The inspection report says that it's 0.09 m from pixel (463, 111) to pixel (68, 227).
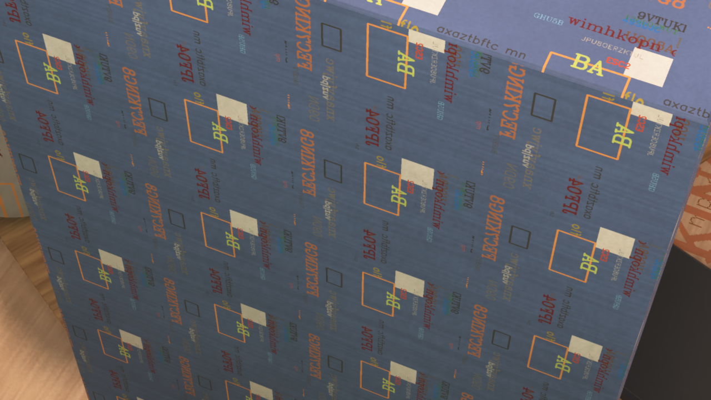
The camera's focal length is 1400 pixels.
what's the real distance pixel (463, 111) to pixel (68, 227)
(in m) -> 0.09 m.
